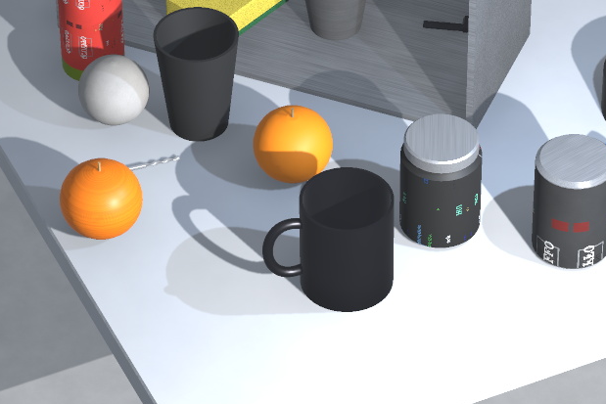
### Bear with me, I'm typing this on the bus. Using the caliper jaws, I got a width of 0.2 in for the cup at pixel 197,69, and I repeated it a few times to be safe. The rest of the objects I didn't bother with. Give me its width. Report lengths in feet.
Roughly 0.2 feet. The 0.2 in figure must have the wrong number or unit.

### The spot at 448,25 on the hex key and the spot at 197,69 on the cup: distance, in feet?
~1 foot

